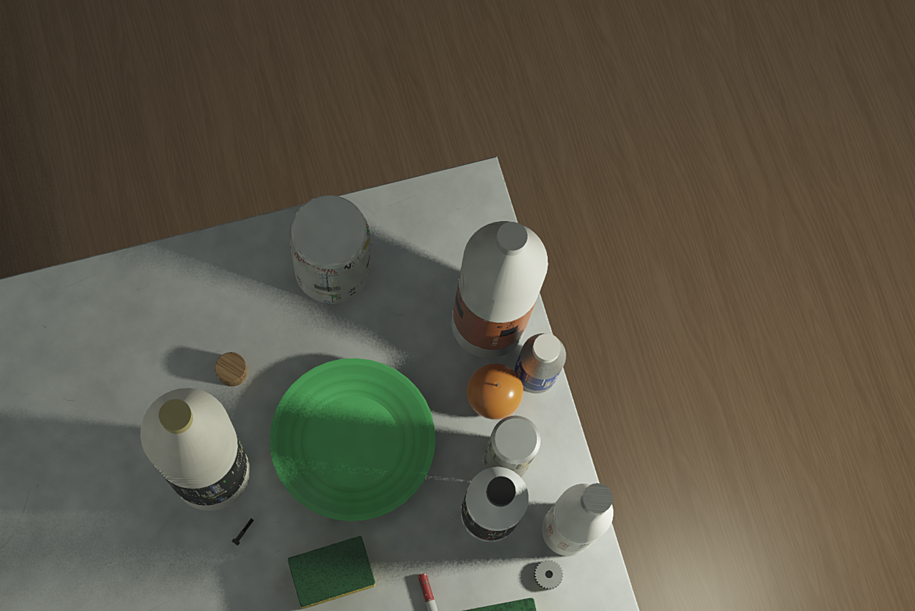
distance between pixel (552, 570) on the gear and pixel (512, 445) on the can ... 18 cm
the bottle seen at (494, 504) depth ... 150 cm
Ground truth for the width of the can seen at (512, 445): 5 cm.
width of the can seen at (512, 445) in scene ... 5 cm
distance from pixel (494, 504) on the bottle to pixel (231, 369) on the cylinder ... 35 cm
